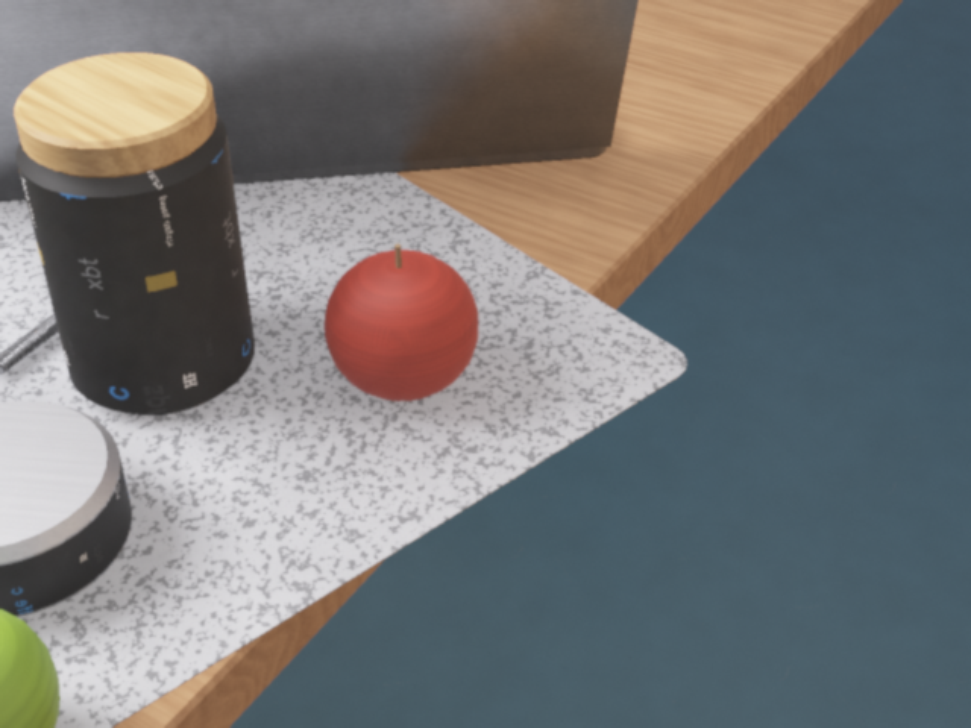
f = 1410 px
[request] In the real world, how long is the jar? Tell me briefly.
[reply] I'd say 14.2 centimeters.
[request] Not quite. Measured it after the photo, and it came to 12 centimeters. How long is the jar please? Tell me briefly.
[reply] 12 centimeters end to end.
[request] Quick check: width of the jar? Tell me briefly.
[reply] 6.3 centimeters
